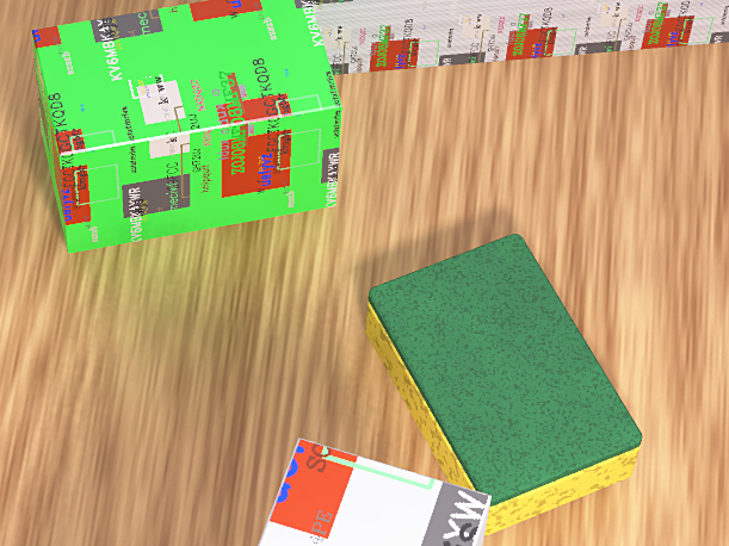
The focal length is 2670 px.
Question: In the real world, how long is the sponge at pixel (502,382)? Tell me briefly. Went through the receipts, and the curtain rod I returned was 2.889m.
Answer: The longest visible dimension of the sponge at pixel (502,382) is 0.111m.

